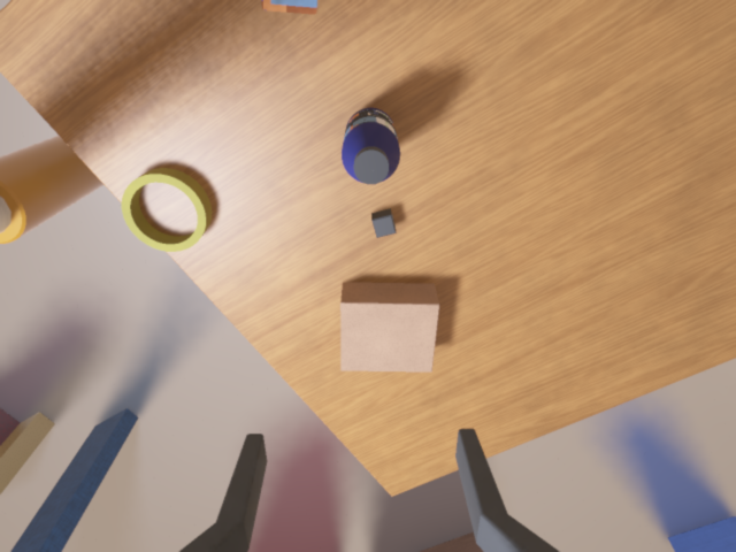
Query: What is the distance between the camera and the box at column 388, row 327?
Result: 0.58 m from the camera.
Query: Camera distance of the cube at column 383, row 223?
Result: I'd estimate 0.544 m.
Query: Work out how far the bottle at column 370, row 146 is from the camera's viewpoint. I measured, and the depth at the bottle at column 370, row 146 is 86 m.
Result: That 86 m doesn't fit this picture. I'd estimate 0.401 m.
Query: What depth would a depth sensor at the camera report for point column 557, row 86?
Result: Maybe 0.495 m.
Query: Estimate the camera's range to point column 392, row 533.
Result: I'd estimate 2.387 m.
